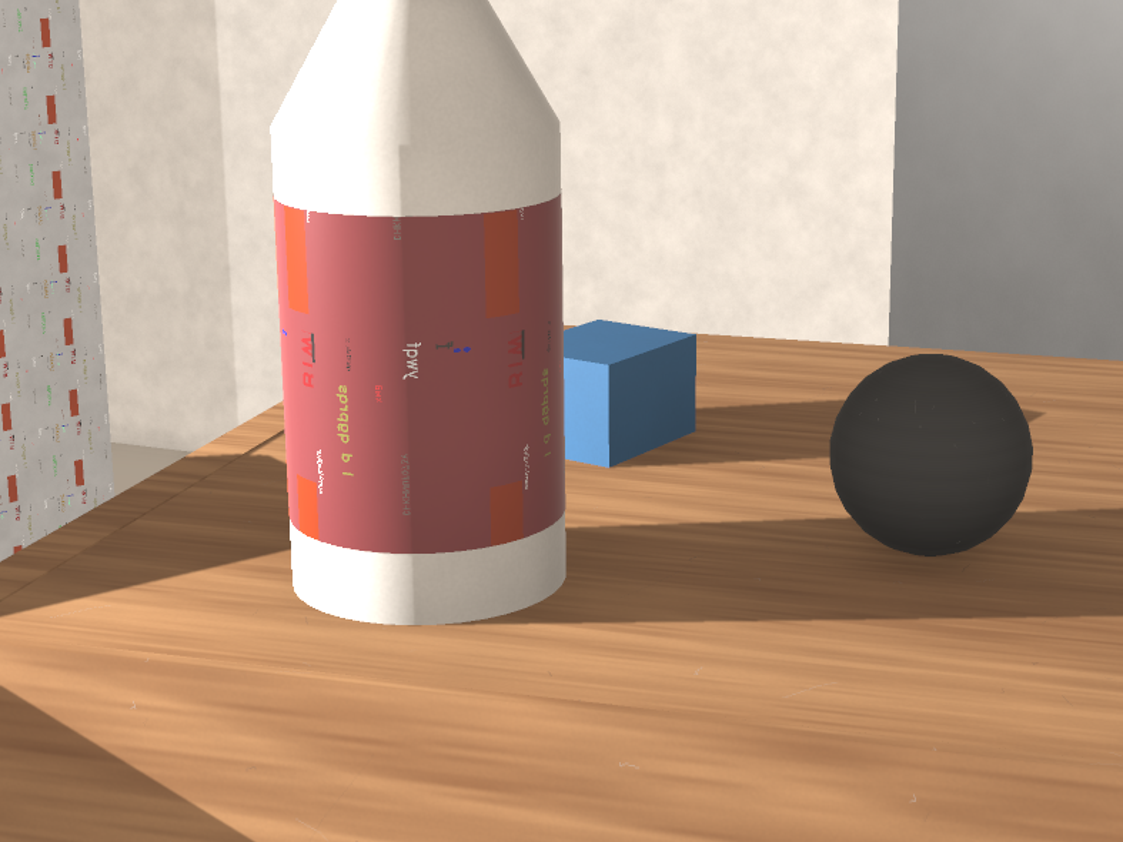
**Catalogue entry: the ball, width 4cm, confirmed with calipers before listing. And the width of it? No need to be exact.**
4cm.

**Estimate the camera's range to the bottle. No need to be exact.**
36cm.

